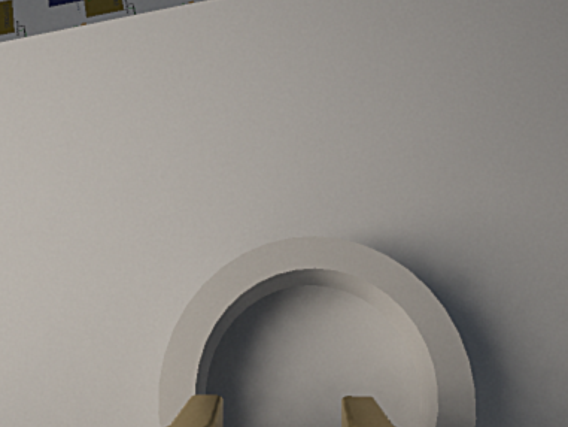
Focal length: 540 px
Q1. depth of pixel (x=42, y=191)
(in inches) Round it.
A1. about 9 inches

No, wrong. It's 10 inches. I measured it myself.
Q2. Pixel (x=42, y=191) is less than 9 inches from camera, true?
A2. no

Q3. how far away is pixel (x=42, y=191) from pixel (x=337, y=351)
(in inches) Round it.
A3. about 6 inches

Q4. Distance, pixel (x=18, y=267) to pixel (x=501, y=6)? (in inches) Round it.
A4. about 11 inches

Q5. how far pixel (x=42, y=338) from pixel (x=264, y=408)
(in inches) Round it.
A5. about 4 inches

